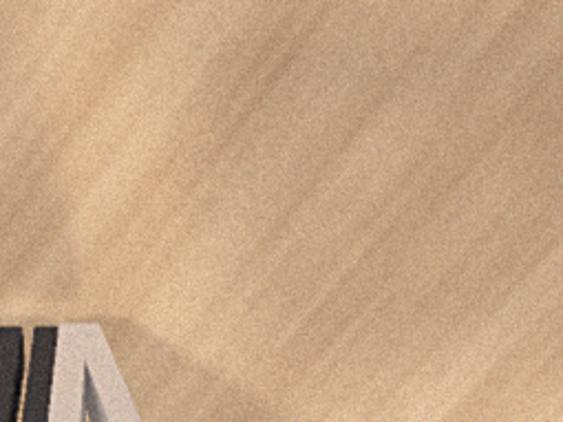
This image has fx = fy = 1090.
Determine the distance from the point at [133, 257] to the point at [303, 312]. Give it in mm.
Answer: 18
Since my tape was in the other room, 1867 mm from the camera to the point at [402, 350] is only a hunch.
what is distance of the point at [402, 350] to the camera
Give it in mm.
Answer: 116
